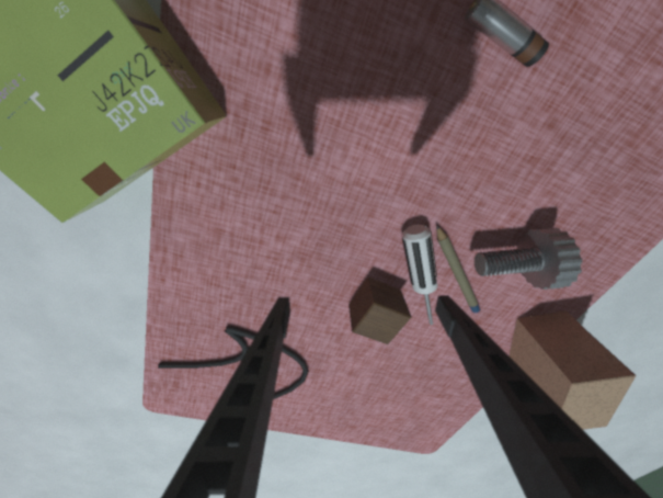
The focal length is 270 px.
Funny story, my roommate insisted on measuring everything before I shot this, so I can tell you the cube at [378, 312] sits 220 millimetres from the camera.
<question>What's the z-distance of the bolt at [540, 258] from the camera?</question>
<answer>~205 millimetres</answer>
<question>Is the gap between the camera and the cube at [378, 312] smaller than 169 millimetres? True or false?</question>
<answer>False</answer>
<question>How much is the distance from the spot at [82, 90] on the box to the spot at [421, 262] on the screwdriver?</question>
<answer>~227 millimetres</answer>
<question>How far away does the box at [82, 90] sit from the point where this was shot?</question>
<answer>~134 millimetres</answer>
